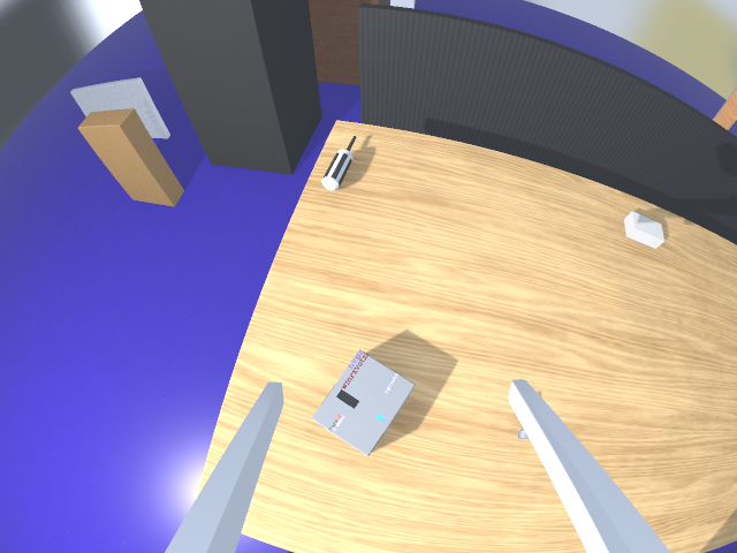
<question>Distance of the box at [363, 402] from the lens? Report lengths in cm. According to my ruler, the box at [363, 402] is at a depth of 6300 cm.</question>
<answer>About 27.3 cm, going by the photo. Is 6300 cm a typo?</answer>
